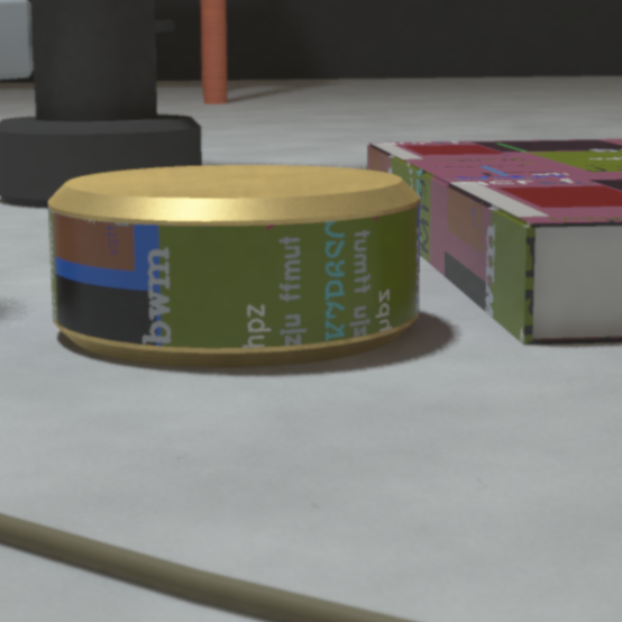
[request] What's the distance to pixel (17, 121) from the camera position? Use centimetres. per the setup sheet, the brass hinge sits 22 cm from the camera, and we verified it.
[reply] 55.5 cm
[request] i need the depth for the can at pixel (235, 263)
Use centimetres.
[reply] 26.4 cm
